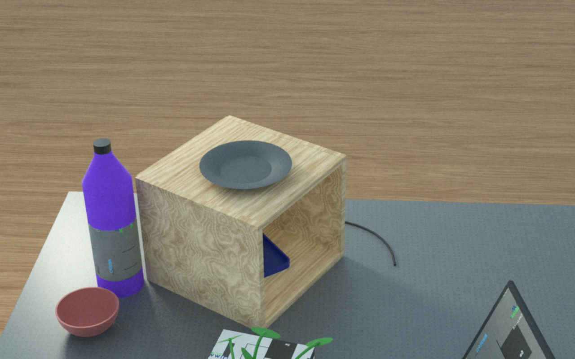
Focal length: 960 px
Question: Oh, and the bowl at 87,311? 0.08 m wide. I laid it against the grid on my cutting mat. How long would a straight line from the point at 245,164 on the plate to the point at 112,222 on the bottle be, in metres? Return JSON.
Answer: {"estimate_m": 0.19}

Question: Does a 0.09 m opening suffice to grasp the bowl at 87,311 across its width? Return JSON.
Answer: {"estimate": true}

